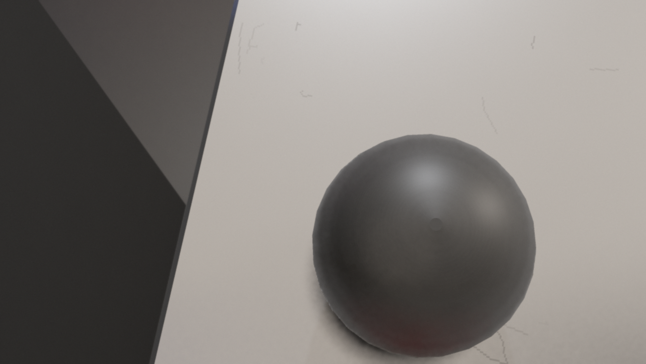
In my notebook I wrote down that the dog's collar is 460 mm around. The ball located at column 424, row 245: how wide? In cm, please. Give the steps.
Depth ≈ 25.7 cm
Endpoints: (313, 250), (535, 241)
Size in pixels = sqrt((535 - 313)^2 + (250 - 241)^2) = 222 px
Focal length ≈ 900 px
Actual size = depth * size in pixels / focal length = 25.7 * 222 / 900 = 6.3 cm
